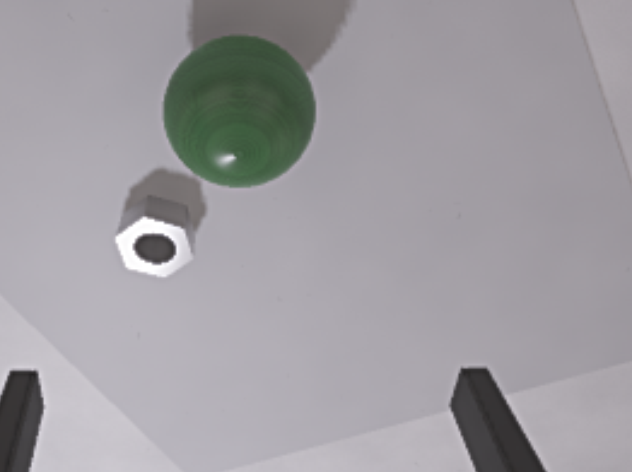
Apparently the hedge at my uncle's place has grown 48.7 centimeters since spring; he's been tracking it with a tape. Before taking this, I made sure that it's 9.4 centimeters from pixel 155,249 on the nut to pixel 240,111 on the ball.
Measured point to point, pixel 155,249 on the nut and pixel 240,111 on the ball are 9.4 centimeters apart.
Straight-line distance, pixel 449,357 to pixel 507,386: 3.2 centimeters.
